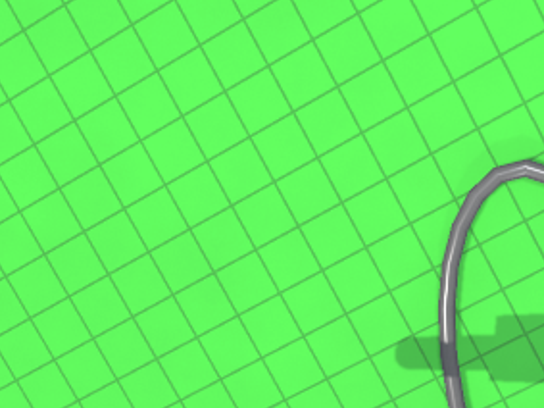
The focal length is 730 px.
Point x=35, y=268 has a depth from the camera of 24.9 centimetres.
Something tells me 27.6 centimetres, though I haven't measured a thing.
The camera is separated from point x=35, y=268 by 24.9 centimetres.
